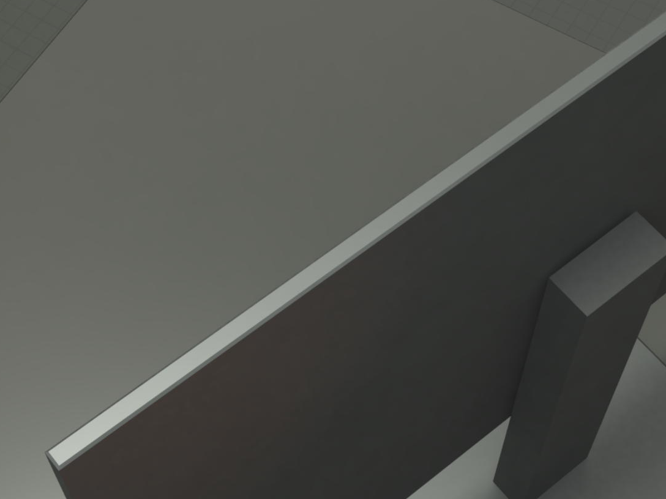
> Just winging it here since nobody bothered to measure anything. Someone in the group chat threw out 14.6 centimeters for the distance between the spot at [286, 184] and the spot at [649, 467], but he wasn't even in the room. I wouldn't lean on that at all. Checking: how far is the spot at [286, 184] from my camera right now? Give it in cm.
103 centimeters.
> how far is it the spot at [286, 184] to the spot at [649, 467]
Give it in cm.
30.5 centimeters.
